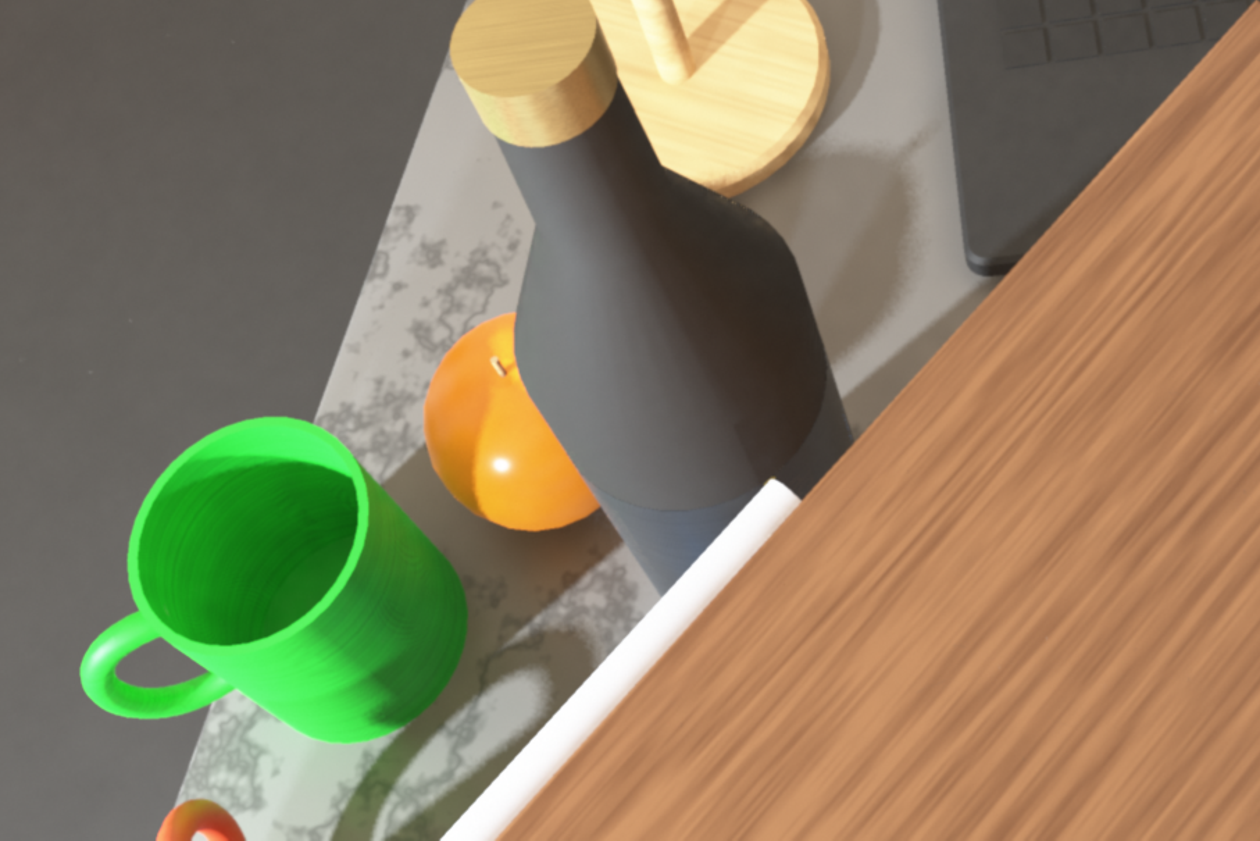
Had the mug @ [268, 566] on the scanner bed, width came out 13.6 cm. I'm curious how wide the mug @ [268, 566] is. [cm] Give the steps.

Real size ≈ 13.6 cm (given)
So the width is 13.6 cm.
